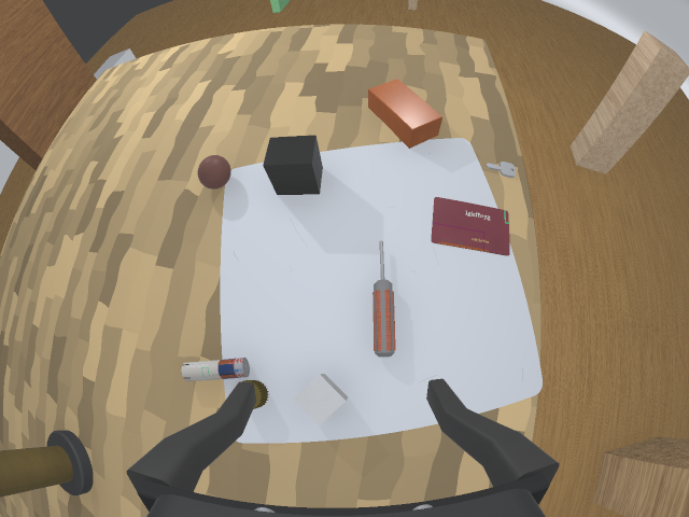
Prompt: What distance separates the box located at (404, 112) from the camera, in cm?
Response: 31 centimetres

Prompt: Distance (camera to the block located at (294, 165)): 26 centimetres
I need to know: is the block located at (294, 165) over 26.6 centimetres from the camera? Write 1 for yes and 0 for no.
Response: 0

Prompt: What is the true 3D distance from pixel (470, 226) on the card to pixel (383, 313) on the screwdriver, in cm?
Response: 12.8 centimetres

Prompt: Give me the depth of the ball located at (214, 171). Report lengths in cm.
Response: 28.8 centimetres

